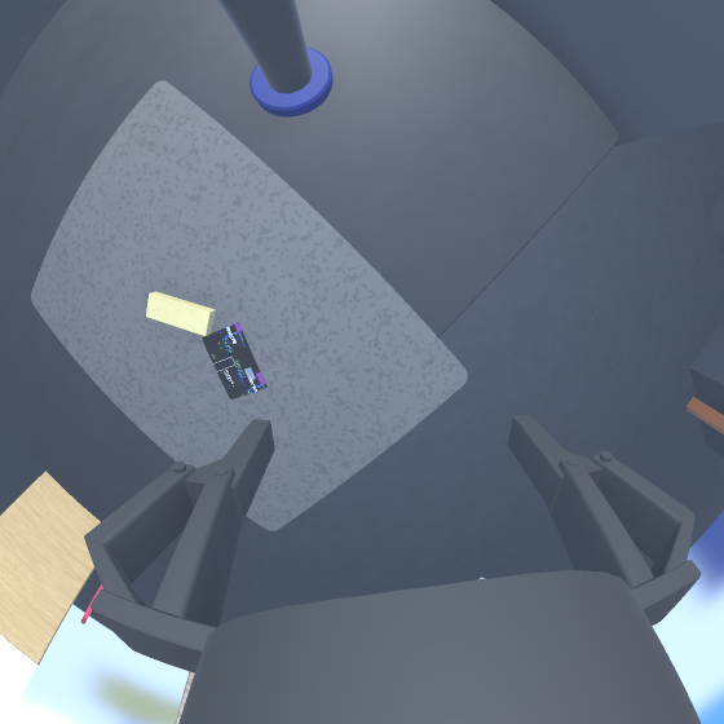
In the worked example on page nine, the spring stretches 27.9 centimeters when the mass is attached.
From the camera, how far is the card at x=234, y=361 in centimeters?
37.6
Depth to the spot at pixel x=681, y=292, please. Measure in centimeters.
106.9
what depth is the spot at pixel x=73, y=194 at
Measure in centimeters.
29.4
